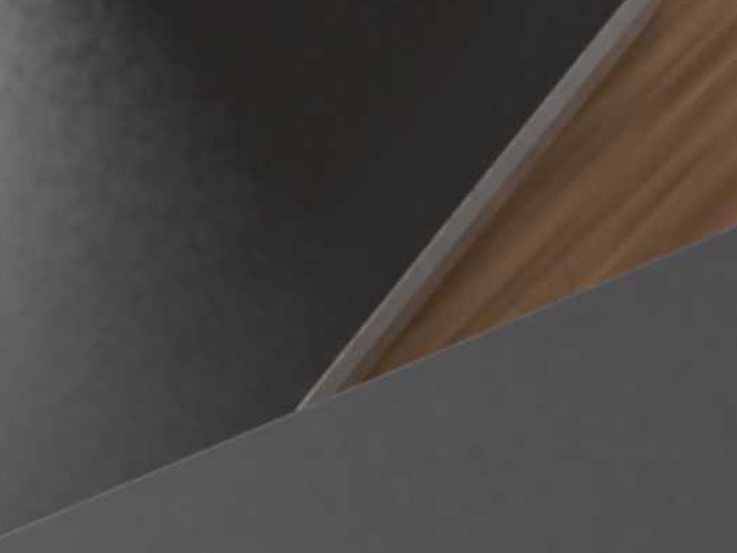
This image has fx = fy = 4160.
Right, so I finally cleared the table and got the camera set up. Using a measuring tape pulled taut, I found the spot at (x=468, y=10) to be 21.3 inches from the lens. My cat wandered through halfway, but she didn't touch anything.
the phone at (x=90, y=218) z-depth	20.4 inches
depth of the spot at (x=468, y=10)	21.3 inches
